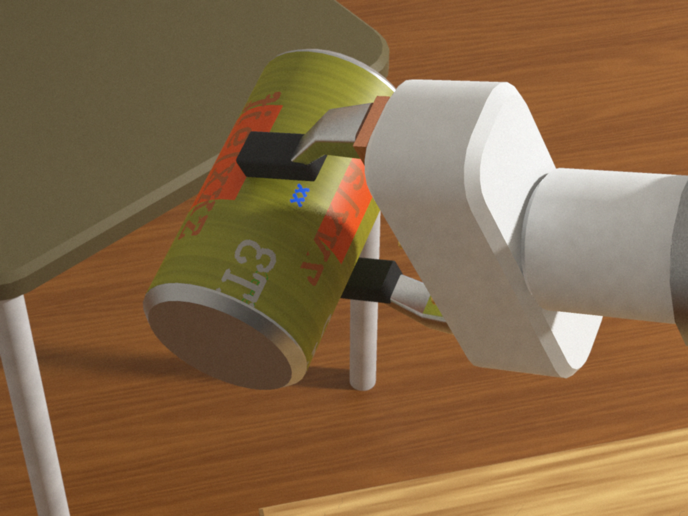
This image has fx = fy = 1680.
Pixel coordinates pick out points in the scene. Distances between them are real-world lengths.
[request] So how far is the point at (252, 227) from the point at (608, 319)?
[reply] approx. 129.6 centimeters
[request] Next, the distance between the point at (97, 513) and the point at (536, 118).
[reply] approx. 75.8 centimeters
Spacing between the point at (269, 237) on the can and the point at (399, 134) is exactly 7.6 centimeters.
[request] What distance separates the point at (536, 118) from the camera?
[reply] approx. 208.6 centimeters
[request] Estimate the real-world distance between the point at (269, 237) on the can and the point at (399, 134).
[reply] 7.6 centimeters
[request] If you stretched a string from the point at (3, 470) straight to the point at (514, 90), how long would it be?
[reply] approx. 126.3 centimeters
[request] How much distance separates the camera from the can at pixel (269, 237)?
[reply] approx. 60.9 centimeters
